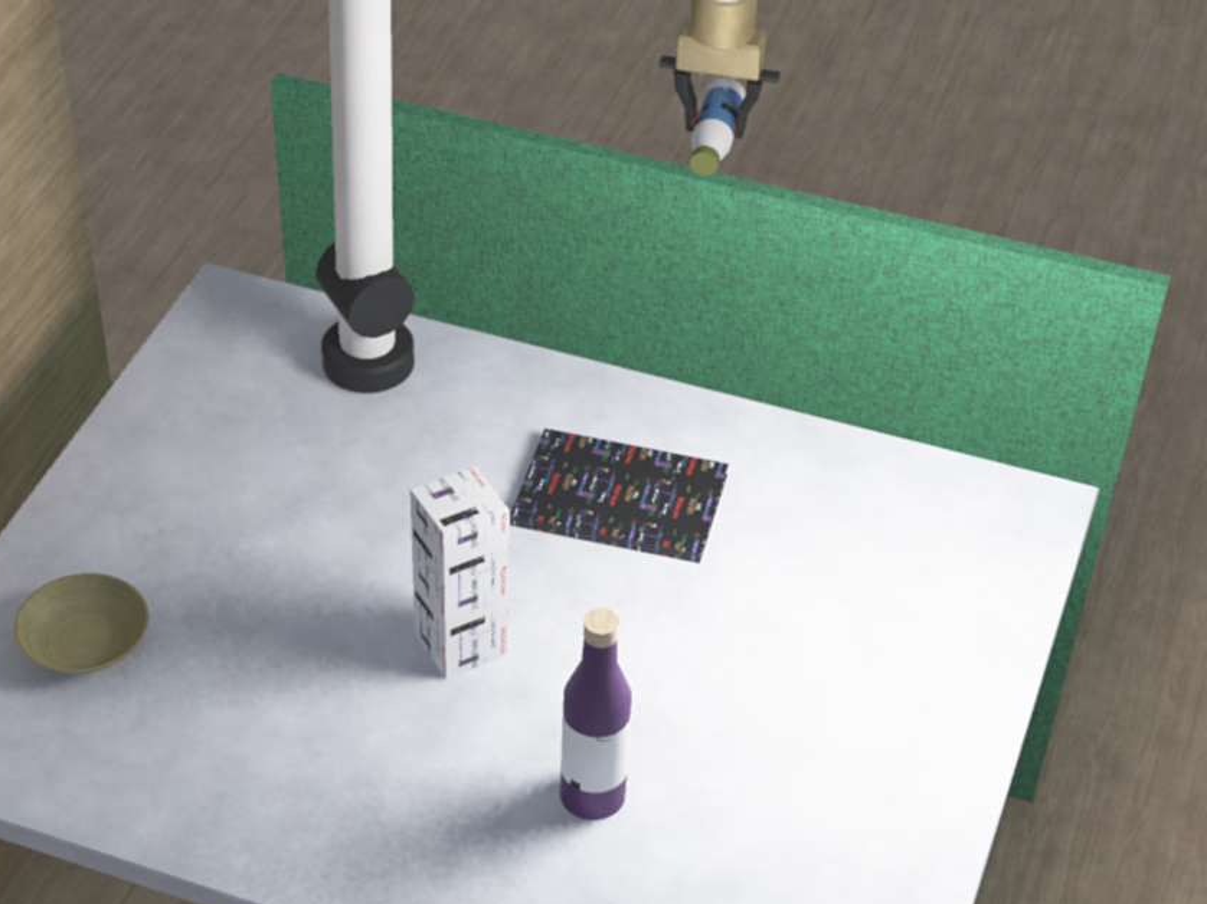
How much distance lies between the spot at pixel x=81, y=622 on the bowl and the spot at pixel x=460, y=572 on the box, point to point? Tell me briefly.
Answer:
Around 0.4m, point to point.
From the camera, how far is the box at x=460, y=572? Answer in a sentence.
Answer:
The box at x=460, y=572 sits about 2.15m away.
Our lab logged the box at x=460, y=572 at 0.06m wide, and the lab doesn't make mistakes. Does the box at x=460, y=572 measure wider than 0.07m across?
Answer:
No
